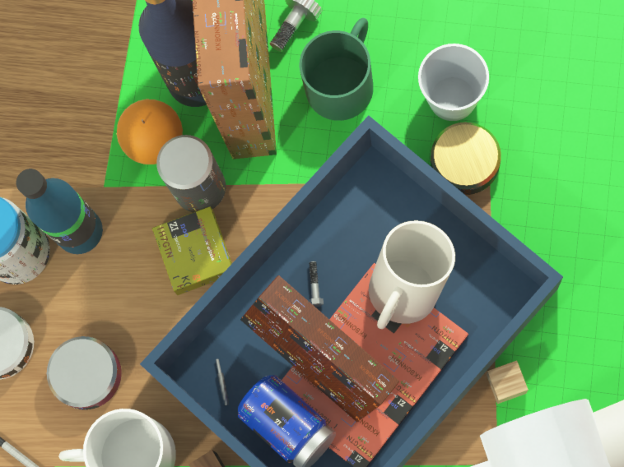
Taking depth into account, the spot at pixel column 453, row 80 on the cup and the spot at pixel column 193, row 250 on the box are 1.3 feet apart.
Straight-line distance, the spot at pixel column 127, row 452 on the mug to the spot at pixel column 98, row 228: 0.9 feet.
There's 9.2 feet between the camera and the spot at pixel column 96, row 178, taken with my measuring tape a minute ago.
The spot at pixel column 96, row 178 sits 9.2 feet from the camera.
